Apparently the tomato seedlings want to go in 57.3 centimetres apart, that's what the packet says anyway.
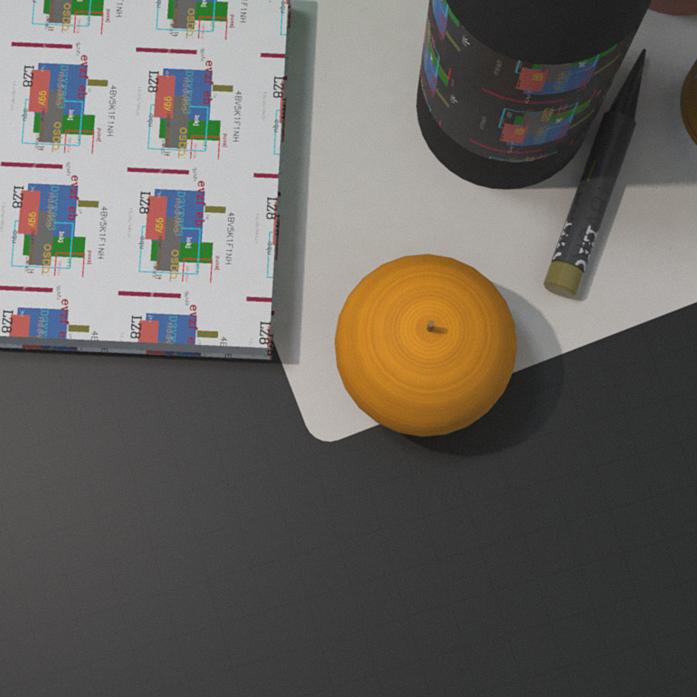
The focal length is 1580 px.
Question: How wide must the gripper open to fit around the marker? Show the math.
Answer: Depth ~ 66.8 cm
Opposite edges: (584, 166), (617, 177)
Apparent size = sqrt((617 - 584)**2 + (177 - 166)**2) = 35 px
True size = depth * apparent size / focal length = 66.8 * 35 / 1580 = 1.5 cm
